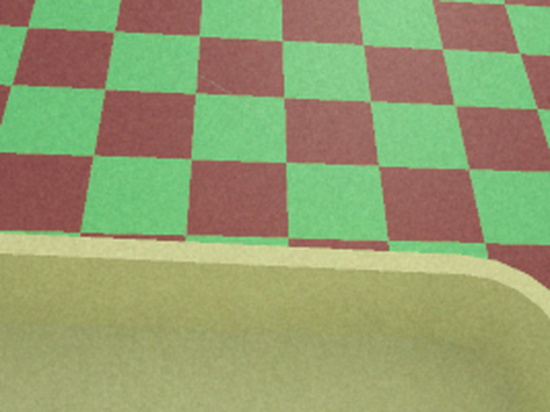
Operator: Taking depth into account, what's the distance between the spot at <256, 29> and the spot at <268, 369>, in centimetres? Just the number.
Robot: 12.9
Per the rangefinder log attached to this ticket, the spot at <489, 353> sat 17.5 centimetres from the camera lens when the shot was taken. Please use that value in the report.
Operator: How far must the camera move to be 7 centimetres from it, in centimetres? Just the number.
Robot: 10.5
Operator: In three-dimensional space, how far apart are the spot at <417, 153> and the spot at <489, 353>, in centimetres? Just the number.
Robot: 7.1
